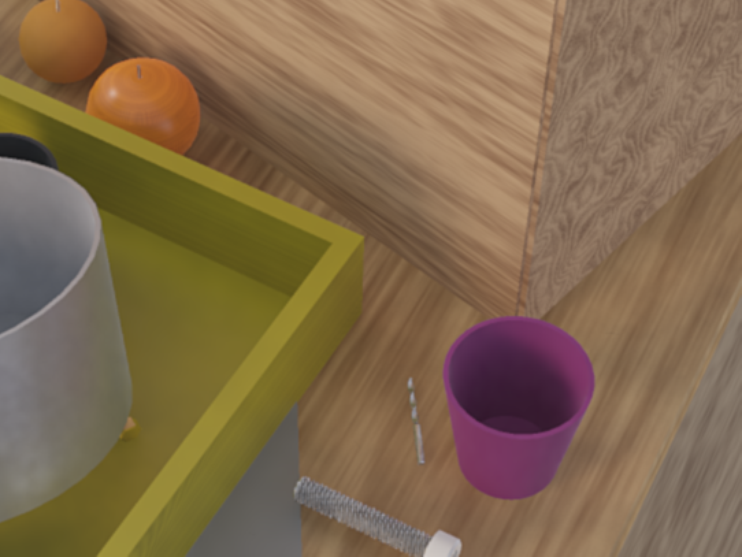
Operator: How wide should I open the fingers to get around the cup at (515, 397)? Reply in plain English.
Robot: Measured across, the cup at (515, 397) comes to 0.077 meters.
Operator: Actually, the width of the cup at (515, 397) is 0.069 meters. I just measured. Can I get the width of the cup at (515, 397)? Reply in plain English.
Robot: The cup at (515, 397) measures 0.069 meters across.
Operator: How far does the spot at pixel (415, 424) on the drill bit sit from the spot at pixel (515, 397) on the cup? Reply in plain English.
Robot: A string stretched from the spot at pixel (515, 397) on the cup to the spot at pixel (415, 424) on the drill bit would measure 0.055 meters.
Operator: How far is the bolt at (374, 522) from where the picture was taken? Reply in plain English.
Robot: Measured from the camera, the bolt at (374, 522) is 0.977 meters away.
